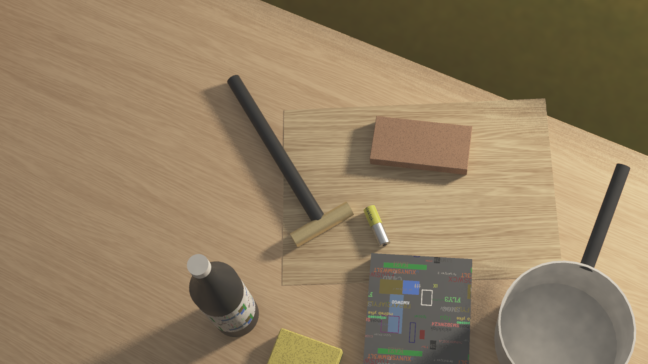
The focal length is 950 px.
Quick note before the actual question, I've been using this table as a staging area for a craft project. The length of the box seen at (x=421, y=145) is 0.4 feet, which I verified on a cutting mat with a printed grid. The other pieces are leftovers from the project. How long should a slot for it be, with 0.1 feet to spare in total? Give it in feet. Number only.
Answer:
0.5
